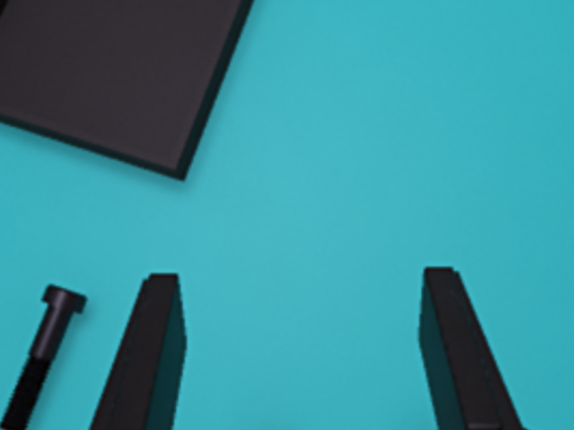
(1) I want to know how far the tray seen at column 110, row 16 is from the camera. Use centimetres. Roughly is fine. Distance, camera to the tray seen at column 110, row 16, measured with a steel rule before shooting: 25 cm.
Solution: 25 cm
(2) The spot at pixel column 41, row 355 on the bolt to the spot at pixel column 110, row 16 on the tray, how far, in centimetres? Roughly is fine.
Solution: ~11 cm
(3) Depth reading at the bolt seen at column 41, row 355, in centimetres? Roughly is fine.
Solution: ~22 cm
